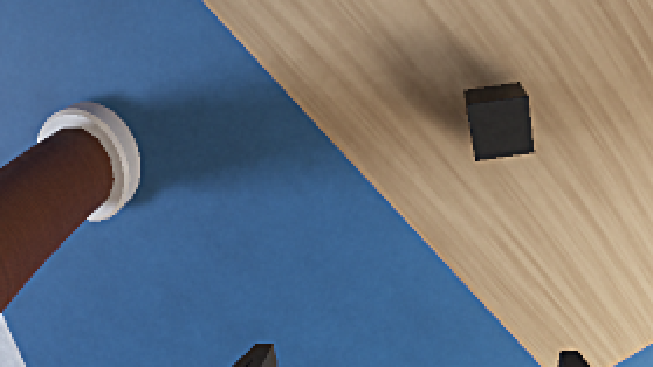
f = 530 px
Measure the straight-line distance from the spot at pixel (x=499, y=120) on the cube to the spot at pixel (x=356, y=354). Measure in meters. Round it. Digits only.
0.24
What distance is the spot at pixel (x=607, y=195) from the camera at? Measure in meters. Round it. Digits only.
0.33
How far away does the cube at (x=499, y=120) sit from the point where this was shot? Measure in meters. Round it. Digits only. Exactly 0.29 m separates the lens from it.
0.29
